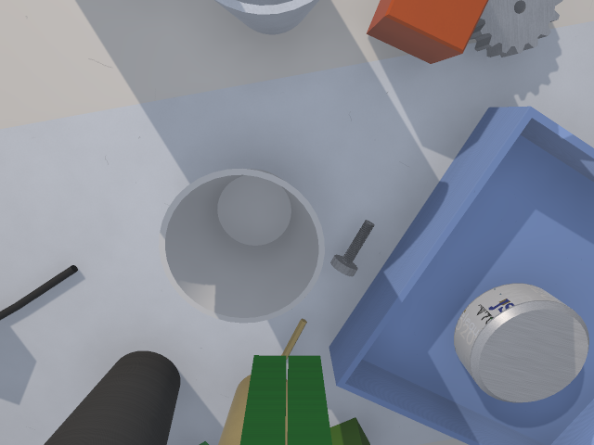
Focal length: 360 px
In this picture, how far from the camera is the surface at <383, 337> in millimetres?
Looks like 288 mm.

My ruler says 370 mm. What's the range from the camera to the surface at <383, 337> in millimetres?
That's given as 370 mm.

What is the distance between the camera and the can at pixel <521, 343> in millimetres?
It's 324 mm away.

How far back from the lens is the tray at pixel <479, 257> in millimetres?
Depth: 348 mm.

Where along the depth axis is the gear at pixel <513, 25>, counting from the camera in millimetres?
It's 273 mm away.

